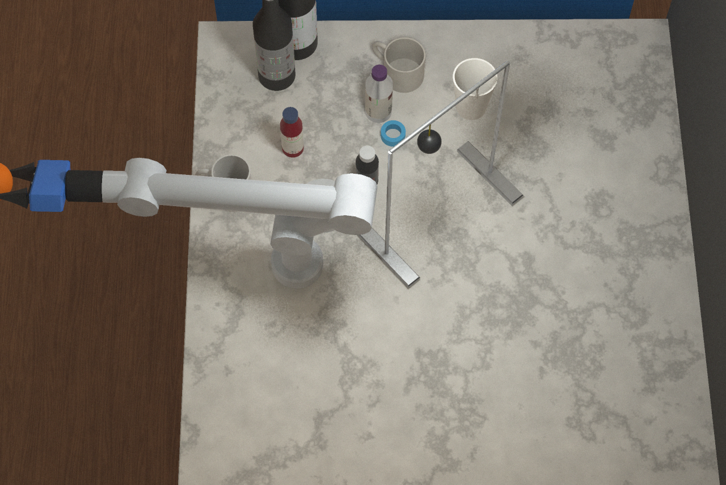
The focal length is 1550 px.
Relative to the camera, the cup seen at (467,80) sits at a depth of 2.77 metres.
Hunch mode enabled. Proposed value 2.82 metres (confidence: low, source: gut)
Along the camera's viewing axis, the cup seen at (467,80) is 2.77 metres out.
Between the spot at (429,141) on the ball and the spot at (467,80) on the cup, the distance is 0.17 metres.
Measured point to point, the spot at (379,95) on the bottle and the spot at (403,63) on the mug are 0.18 metres apart.
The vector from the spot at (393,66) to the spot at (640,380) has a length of 0.81 metres.
